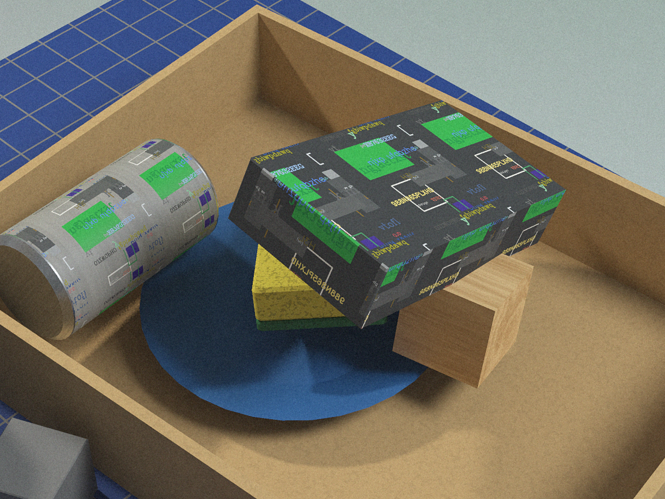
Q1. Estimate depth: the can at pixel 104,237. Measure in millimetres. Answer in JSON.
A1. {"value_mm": 744}

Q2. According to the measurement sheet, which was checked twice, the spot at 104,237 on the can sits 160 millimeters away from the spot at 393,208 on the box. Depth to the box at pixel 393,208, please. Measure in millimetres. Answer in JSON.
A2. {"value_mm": 684}

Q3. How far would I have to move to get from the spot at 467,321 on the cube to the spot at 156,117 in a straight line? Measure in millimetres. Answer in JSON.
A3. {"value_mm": 263}

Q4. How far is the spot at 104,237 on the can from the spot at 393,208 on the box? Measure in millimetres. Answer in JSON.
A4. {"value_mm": 160}

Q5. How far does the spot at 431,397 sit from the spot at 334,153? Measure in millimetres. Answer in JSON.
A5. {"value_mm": 153}

